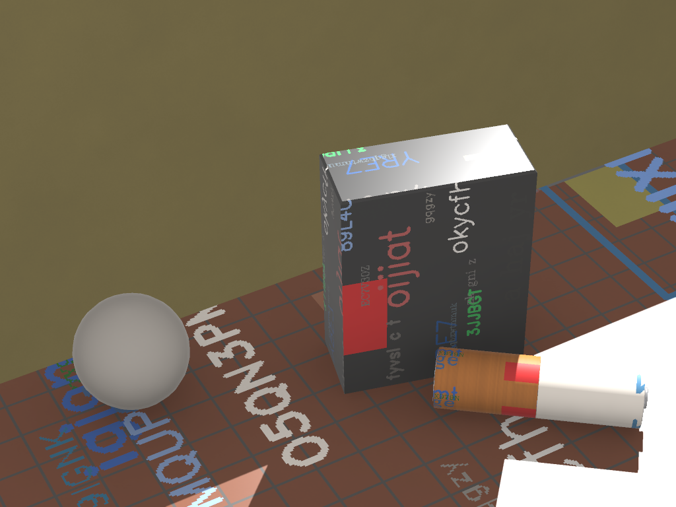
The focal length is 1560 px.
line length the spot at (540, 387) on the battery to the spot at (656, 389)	5 cm.
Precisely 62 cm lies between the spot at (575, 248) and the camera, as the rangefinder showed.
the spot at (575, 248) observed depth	62 cm.
